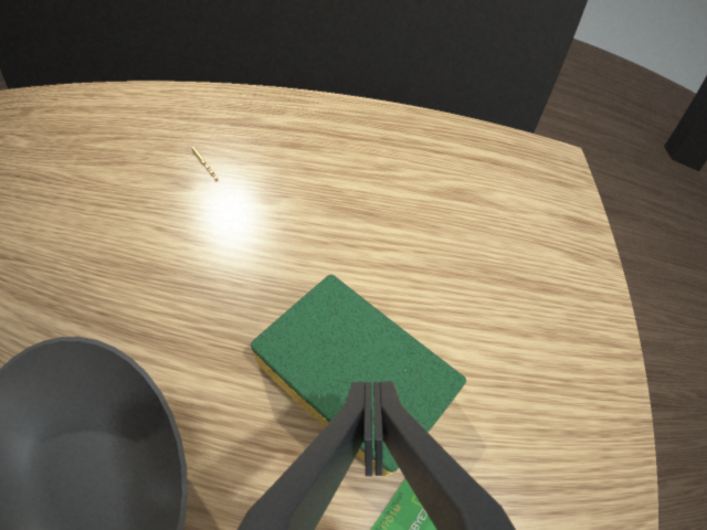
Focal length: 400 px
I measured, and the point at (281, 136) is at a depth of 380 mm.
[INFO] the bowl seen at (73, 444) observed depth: 191 mm
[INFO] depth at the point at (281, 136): 380 mm
